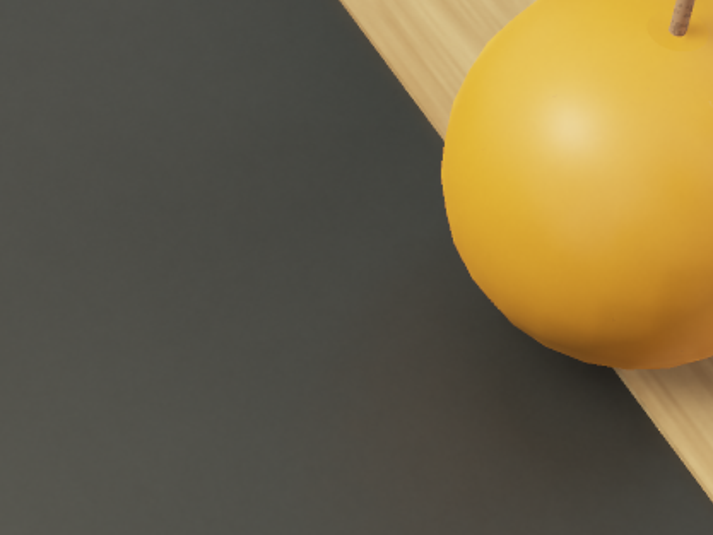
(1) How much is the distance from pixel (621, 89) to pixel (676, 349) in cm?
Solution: 3.9 cm
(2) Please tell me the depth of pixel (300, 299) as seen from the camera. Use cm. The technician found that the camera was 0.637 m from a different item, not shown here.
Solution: 25.5 cm
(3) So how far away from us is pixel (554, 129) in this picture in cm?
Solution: 21.2 cm
